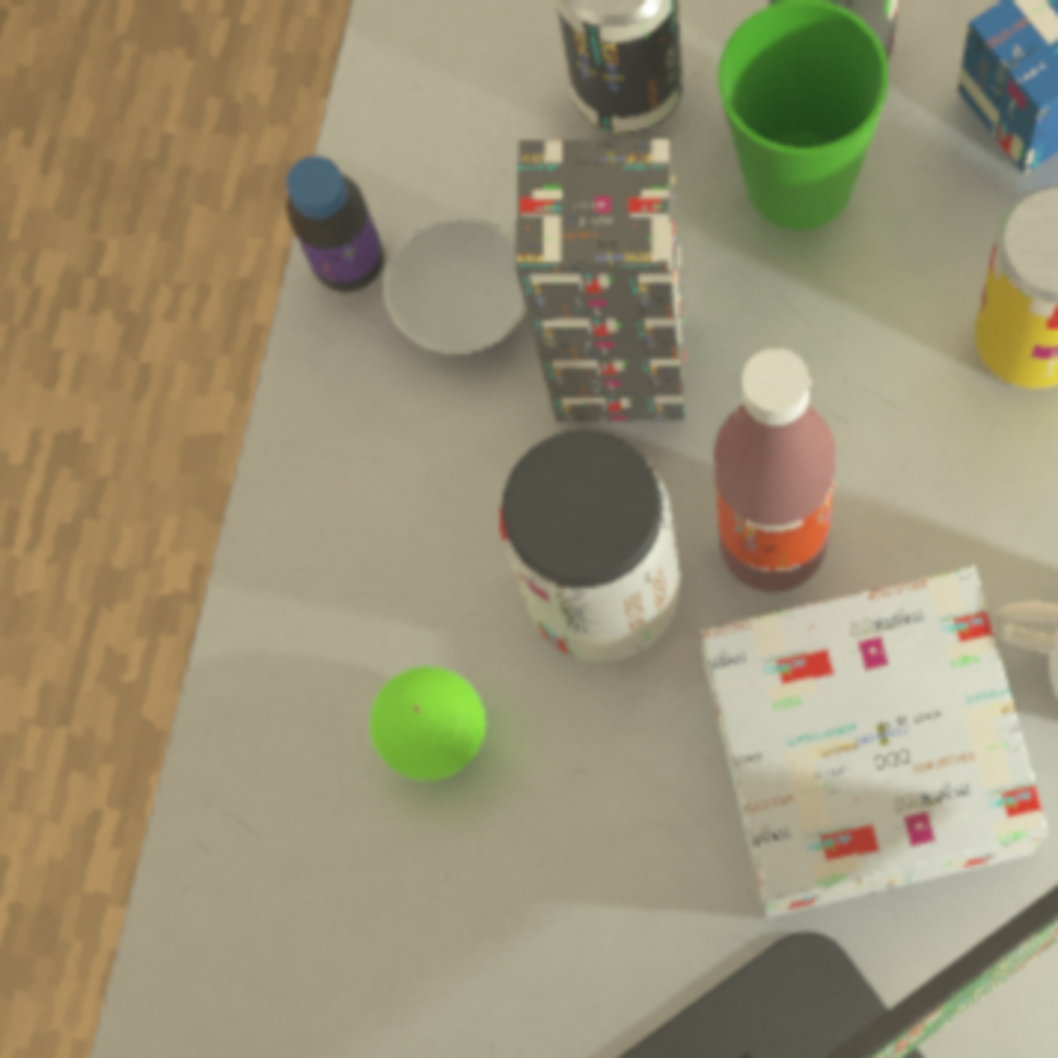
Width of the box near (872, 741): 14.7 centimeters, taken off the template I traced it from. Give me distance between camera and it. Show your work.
Actual size = 14.7 cm (given)
Opposite edges: (731, 774), (1011, 707)
Apparent size = sqrt((1011 - 731)^2 + (774 - 707)^2) = 288 px
Focal length: about 2080 px
Depth = focal length * actual size / apparent size = 2080 * 14.7 / 288 = 106.2 cm
